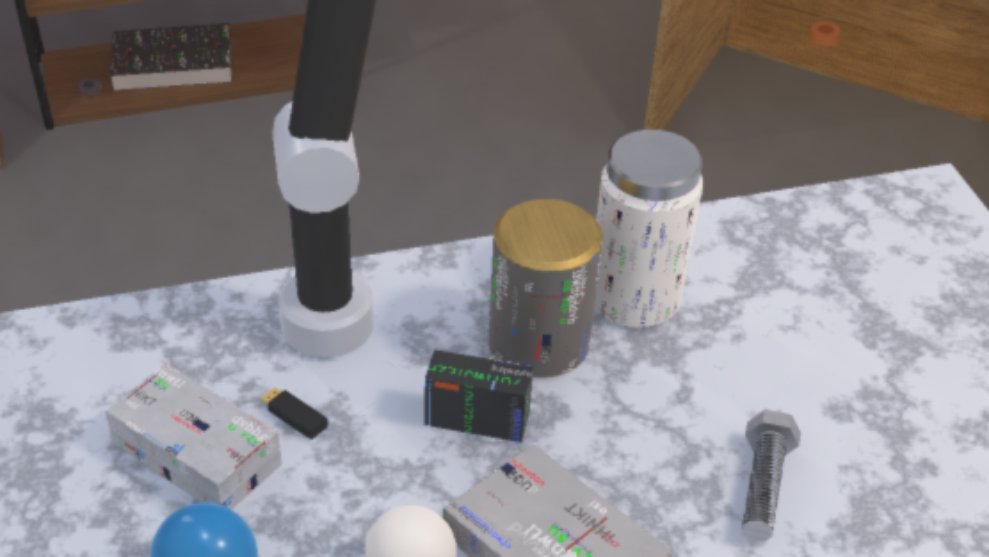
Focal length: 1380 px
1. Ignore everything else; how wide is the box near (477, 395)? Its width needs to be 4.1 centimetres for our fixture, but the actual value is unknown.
around 7.1 centimetres
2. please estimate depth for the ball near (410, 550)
around 82.8 centimetres
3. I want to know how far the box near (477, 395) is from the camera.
around 92.8 centimetres
